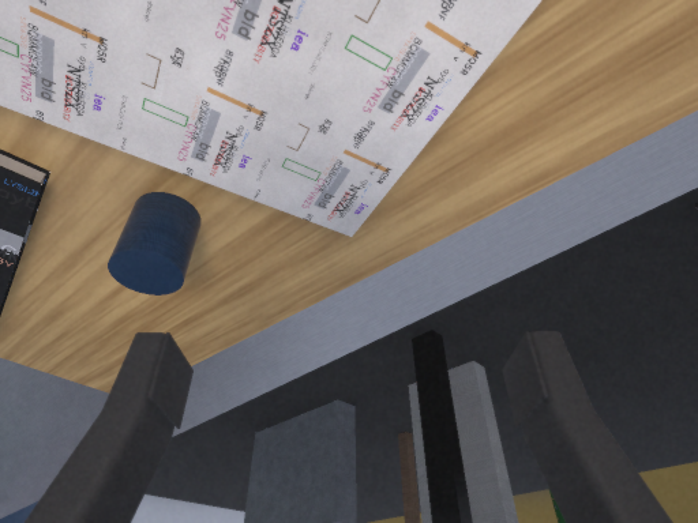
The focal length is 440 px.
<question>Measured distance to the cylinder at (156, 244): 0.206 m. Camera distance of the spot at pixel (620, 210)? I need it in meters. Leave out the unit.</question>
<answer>0.241</answer>
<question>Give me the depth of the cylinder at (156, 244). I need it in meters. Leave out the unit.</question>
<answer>0.206</answer>
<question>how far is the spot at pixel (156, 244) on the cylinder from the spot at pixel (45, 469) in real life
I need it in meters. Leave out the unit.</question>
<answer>0.609</answer>
